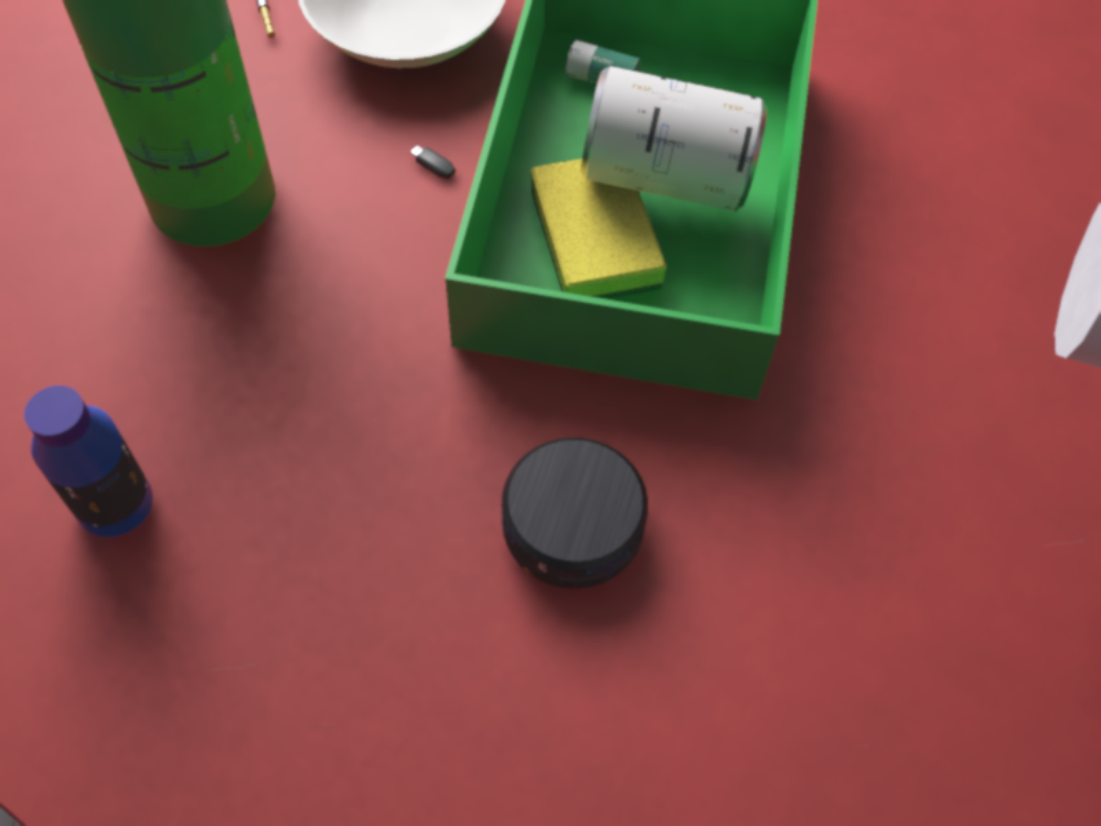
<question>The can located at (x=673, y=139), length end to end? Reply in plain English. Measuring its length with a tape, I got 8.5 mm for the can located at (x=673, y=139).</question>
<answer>About 108 mm, going by the photo. Is 8.5 mm a typo?</answer>
